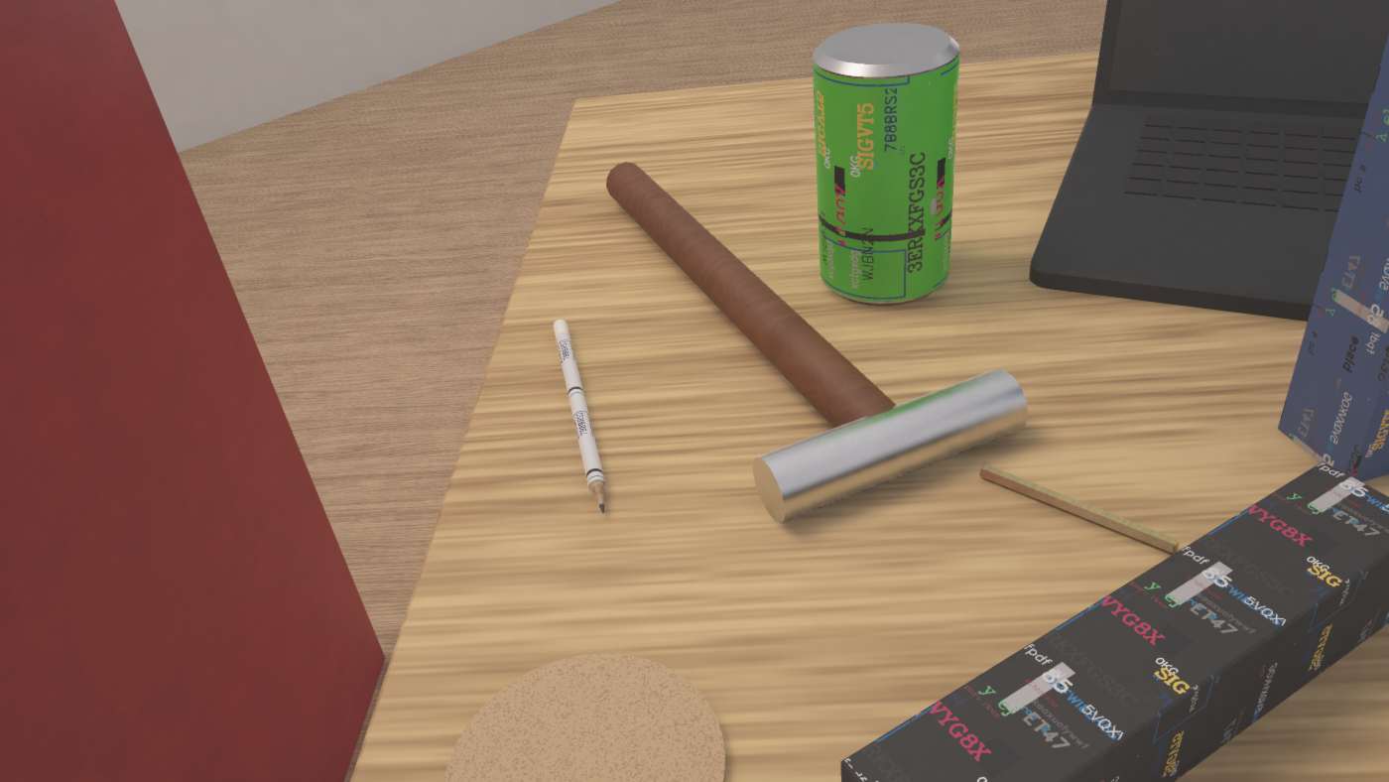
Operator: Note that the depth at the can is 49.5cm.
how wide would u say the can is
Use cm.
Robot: 6.6 centimetres.
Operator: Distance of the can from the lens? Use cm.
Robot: 49.5 centimetres.
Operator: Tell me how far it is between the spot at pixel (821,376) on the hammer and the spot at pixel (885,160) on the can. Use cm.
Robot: 11.4 centimetres.
